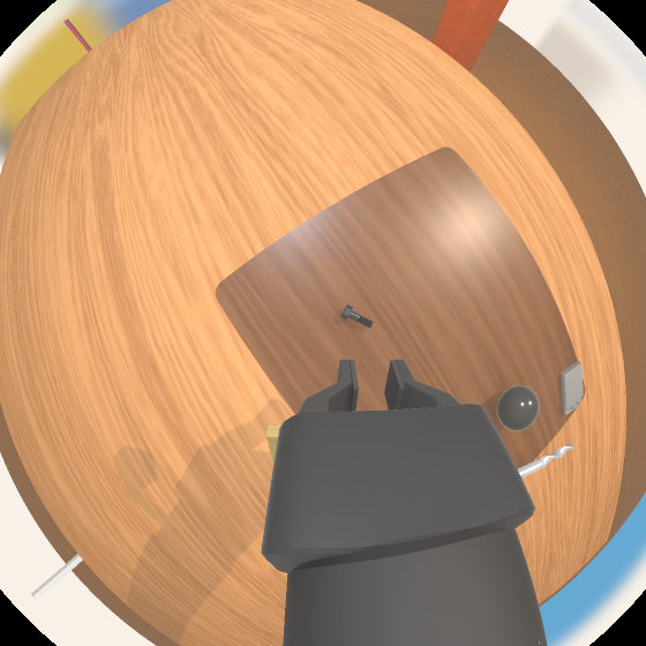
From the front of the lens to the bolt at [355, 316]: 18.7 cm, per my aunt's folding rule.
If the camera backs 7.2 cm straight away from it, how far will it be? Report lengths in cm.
Going by the figure you gave, it's 25.9 cm.
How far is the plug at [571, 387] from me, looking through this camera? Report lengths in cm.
The z-distance from the camera to the plug at [571, 387] is 18.3 cm.
